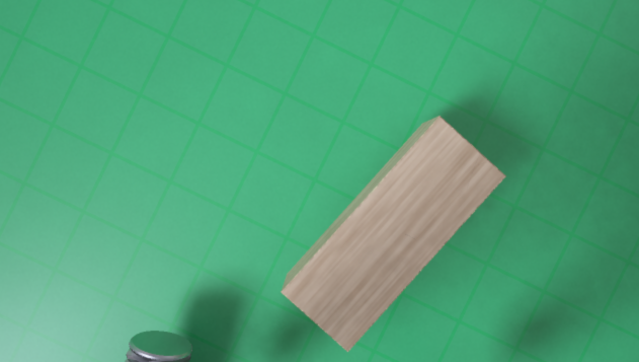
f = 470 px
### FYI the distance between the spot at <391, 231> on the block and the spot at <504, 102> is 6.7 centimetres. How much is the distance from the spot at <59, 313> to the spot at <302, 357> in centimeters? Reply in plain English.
It comes to 8.8 centimetres.

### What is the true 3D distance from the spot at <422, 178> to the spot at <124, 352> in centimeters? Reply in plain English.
12.2 centimetres

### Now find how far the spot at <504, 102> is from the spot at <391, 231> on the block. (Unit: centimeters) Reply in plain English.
I get 6.7 centimetres.

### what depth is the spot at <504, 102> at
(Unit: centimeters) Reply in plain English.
The camera is 16.9 centimetres from the spot at <504, 102>.

